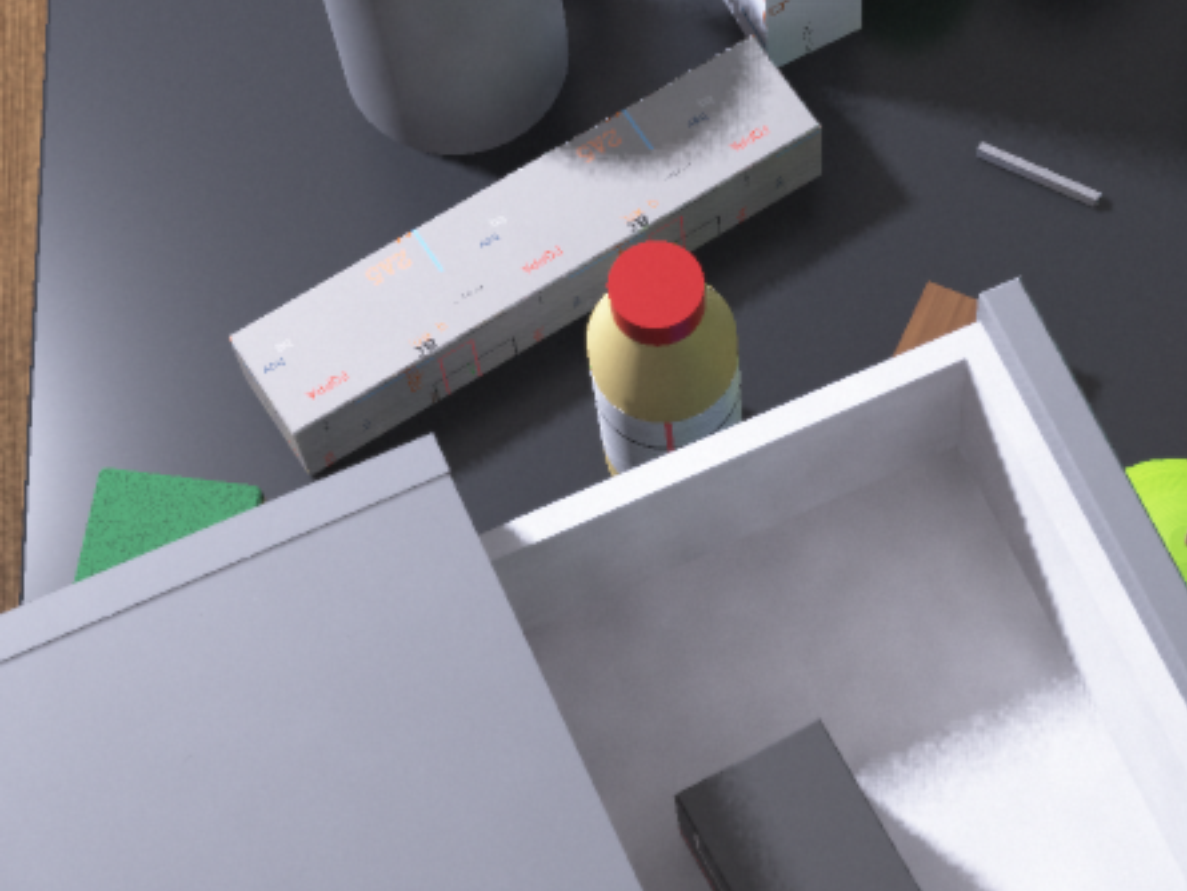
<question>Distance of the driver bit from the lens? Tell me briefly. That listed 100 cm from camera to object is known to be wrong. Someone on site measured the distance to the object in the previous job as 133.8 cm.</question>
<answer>It's about 110.3 cm away.</answer>
